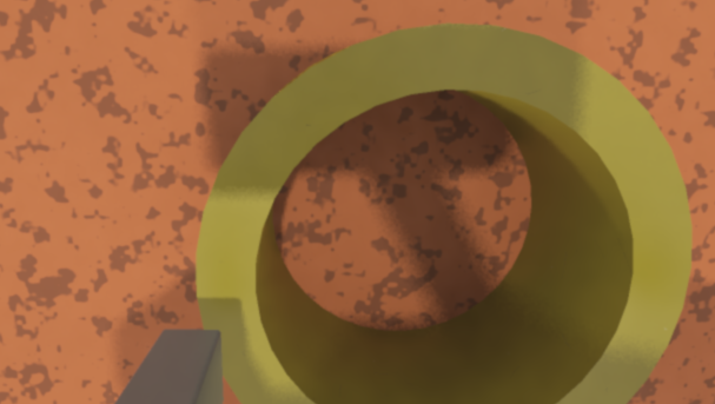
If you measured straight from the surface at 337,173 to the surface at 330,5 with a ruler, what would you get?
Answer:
approx. 4.6 centimeters
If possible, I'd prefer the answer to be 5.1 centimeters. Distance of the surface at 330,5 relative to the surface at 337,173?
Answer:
approx. 4.6 centimeters
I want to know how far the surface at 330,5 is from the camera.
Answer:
approx. 13.3 centimeters
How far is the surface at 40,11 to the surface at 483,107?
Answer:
approx. 12.3 centimeters
